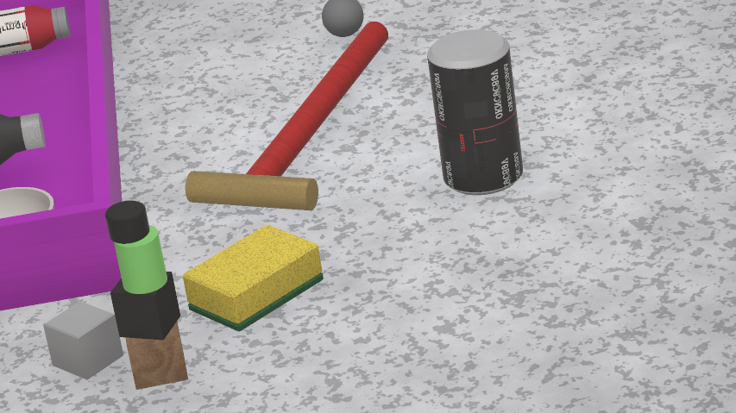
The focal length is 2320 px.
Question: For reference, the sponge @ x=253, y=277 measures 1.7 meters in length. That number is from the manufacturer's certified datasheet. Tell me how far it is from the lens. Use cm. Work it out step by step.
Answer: 1.7 meters can't be right, so I'll go by the picture.
Real size ~ 10.6 cm
Edge pixels: (196, 311), (313, 242)
Size in pixels = sqrt((313 - 196)**2 + (311 - 242)**2) = 136 px
Distance from the camera = focal length * real size / size in pixels = 2320 * 10.6 / 136 = 180.8 cm
